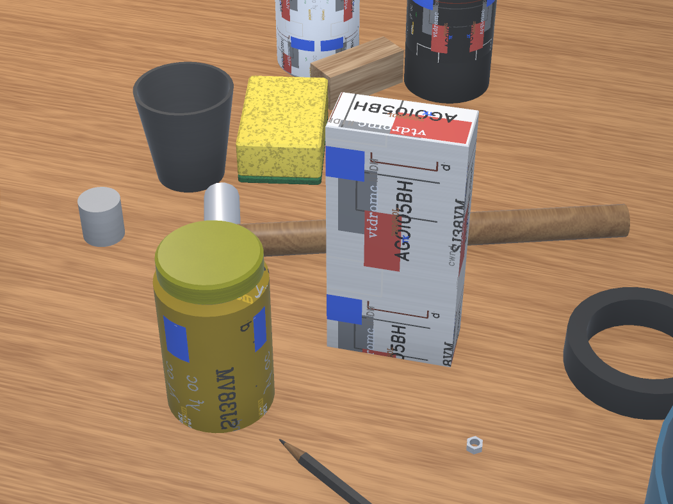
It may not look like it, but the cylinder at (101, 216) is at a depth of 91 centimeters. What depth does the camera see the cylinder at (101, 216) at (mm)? 910 millimetres
